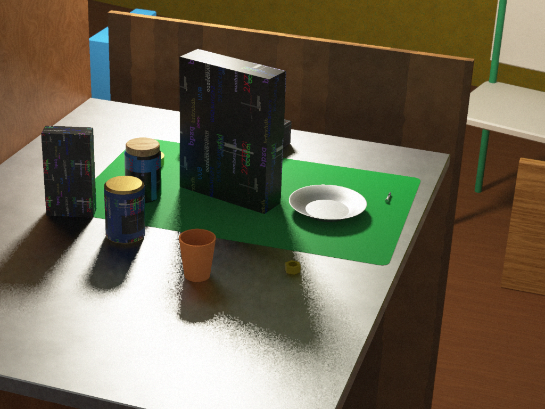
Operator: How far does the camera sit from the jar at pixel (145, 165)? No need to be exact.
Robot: 2.2 meters
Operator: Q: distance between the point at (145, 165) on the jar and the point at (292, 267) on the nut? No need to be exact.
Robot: 0.4 meters
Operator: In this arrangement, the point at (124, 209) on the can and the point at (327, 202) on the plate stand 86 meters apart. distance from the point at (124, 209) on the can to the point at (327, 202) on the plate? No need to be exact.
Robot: It looks closer to 0.4 meters, so I'd double-check that 86 meters.
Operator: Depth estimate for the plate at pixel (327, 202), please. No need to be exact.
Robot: 2.2 meters
